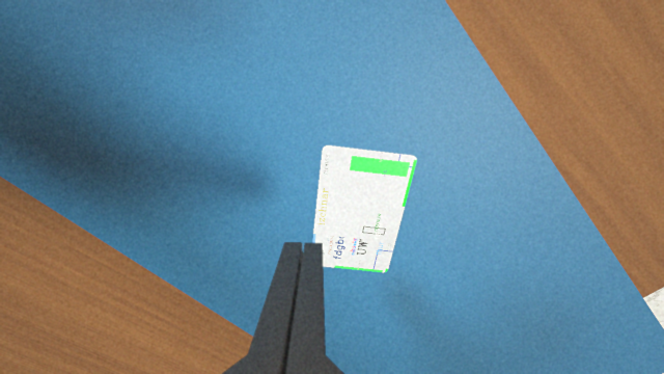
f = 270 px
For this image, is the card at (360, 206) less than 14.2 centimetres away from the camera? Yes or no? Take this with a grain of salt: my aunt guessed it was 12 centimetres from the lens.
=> no
